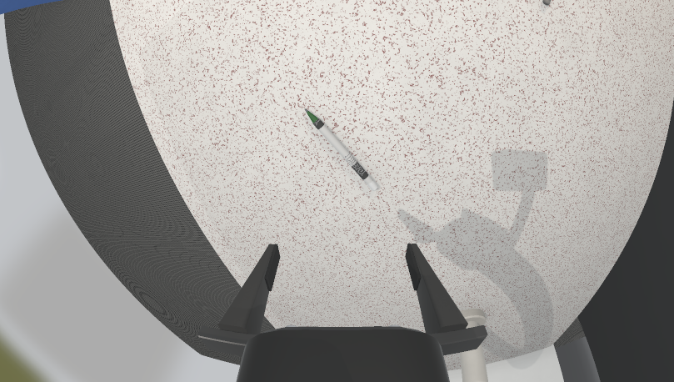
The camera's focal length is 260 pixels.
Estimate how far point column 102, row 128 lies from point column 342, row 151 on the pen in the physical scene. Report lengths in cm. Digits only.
220.1
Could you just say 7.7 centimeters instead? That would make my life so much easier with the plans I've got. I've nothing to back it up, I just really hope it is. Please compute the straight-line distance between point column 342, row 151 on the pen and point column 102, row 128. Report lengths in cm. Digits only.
220.1
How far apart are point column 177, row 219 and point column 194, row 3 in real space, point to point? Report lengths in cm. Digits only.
197.2
